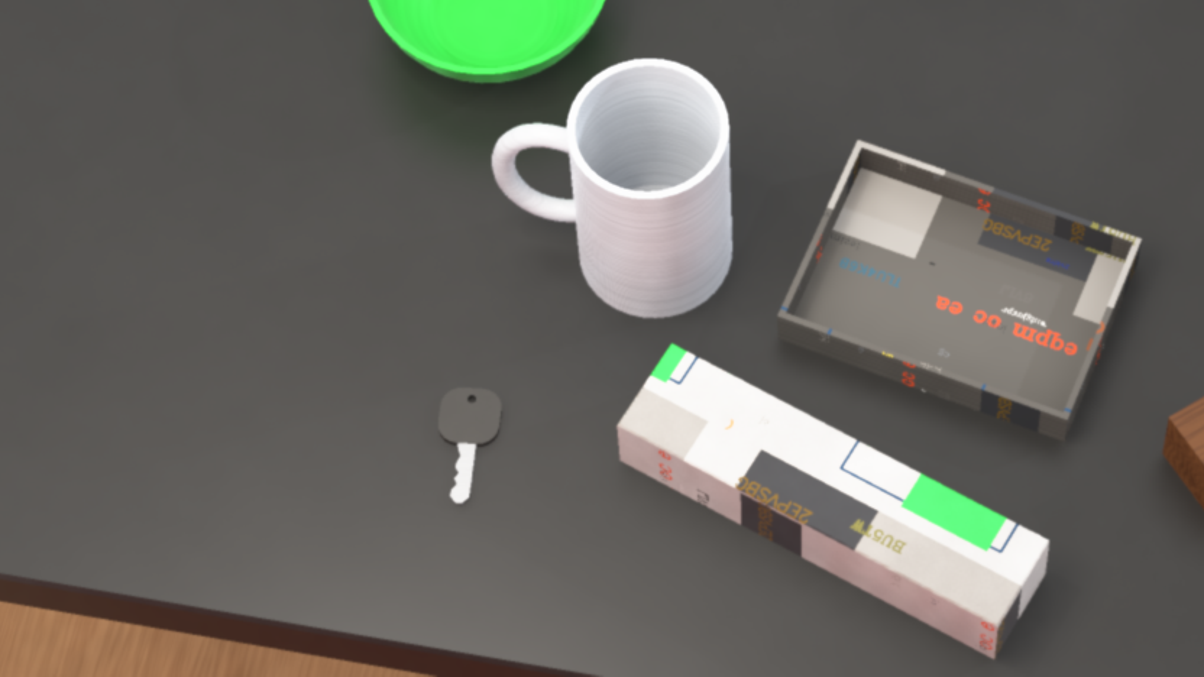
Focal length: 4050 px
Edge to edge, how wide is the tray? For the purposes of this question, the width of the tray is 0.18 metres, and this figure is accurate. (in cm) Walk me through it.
True size ≈ 18.0 cm (from the question)
No estimate is needed, so the answer is 18.0 cm.
